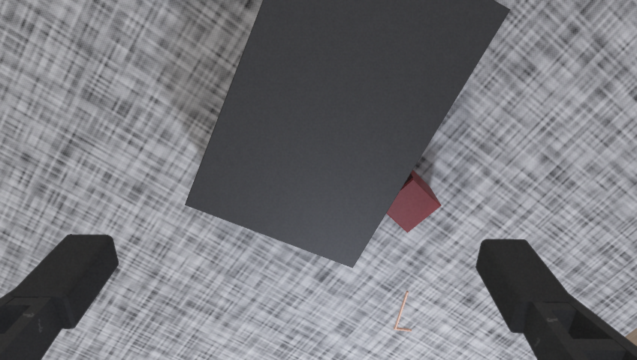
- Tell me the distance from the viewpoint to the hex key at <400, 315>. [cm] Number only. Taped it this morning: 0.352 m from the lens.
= 35.2
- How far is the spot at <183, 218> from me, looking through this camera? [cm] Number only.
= 31
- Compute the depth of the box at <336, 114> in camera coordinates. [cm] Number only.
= 22.1
